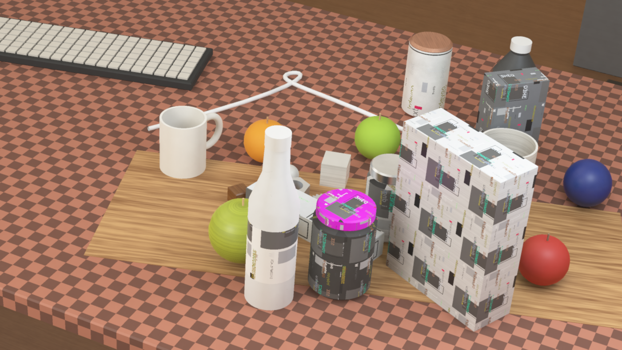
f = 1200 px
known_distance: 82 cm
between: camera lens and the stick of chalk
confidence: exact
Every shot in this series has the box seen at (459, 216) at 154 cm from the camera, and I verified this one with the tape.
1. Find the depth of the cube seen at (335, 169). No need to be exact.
184 cm
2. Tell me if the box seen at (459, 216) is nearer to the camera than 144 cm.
No
